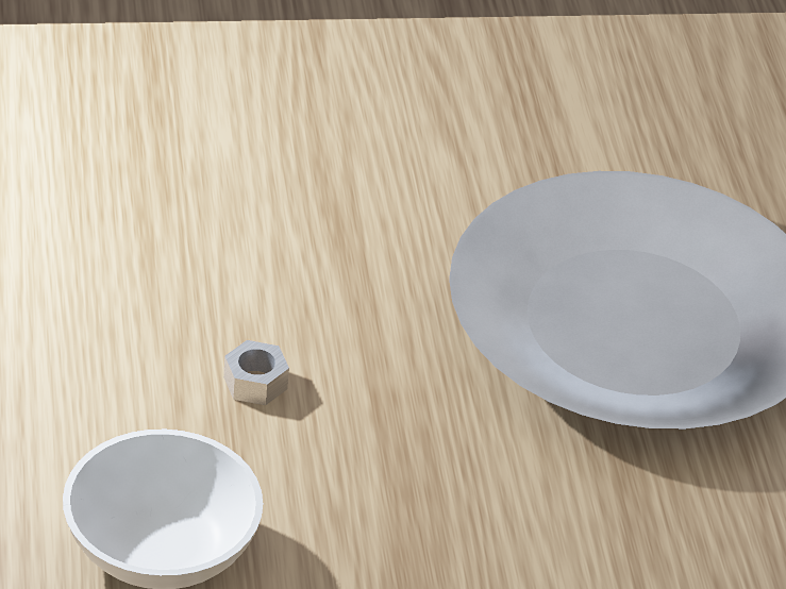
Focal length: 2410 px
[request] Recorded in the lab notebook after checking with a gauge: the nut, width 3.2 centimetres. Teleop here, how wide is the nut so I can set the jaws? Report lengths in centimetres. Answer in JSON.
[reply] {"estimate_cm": 3.2}
